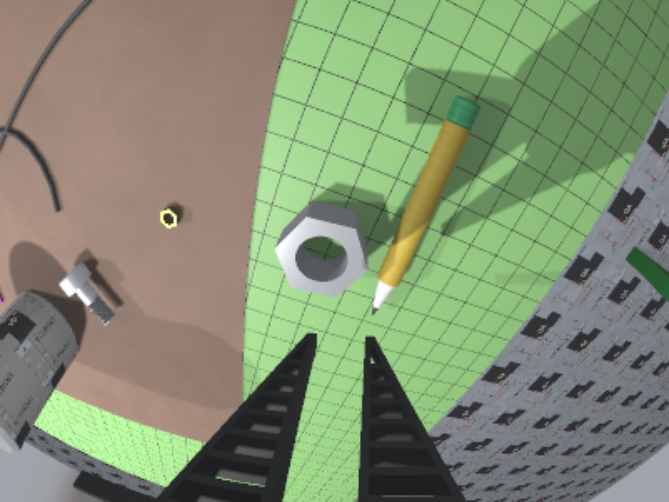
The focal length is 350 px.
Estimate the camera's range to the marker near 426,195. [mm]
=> 151
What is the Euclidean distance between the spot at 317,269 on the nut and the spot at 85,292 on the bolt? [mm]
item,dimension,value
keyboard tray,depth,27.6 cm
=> 155
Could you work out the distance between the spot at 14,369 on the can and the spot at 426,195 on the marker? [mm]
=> 282
